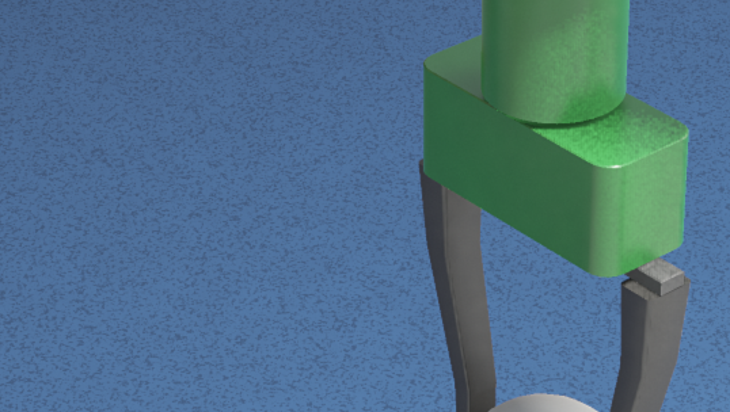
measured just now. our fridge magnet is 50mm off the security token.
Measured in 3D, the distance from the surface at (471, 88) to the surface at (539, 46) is 47mm.
